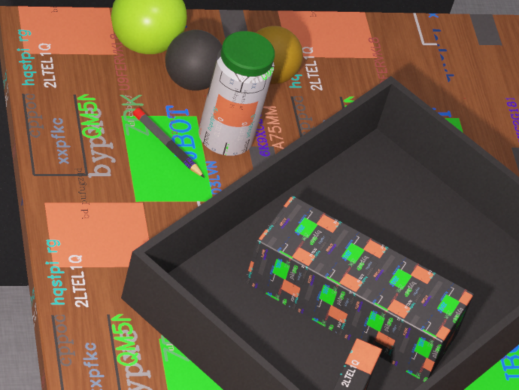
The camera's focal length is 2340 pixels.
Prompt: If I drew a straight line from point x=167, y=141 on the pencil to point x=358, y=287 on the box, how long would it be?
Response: Approx. 0.3 m.

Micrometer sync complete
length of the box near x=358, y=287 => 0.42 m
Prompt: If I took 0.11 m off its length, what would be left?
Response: 0.31 m.

